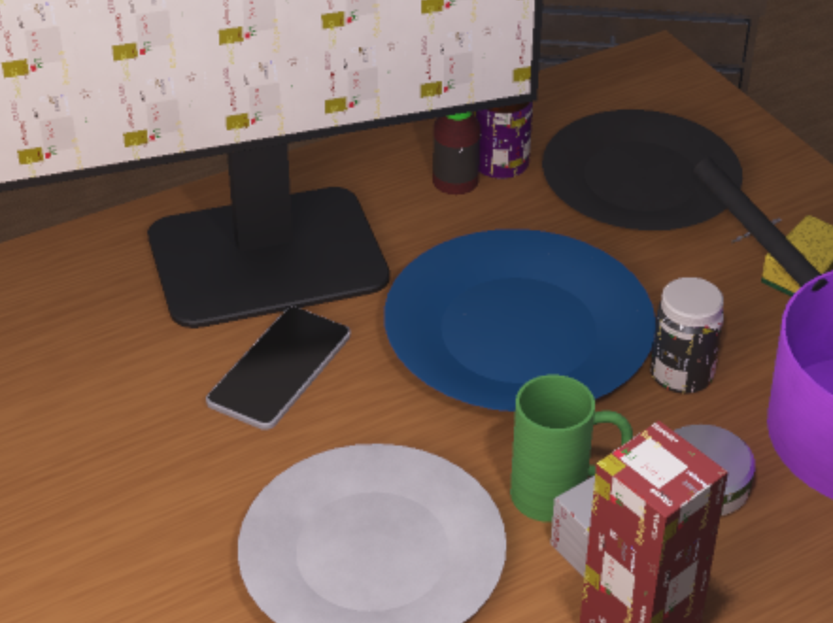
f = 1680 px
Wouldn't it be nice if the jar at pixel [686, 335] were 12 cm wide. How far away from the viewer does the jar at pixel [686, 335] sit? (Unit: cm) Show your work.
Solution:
Physical span ≈ 5.6 cm
Endpoints: (656, 331), (718, 339)
Span in the image = √((718 − 656)² + (339 − 331)²) = 63 px
Depth = focal length × physical span / span in the image = 1680 × 5.6 / 63 = 149.3 cm
